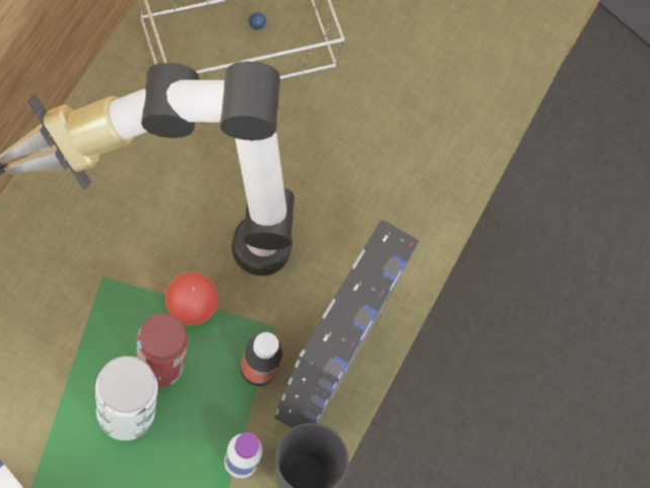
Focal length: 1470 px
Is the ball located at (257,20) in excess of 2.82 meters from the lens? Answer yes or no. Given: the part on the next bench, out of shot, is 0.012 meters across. no
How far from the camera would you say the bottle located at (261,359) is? 1.86 meters
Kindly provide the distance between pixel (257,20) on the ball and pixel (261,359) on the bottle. 0.53 meters
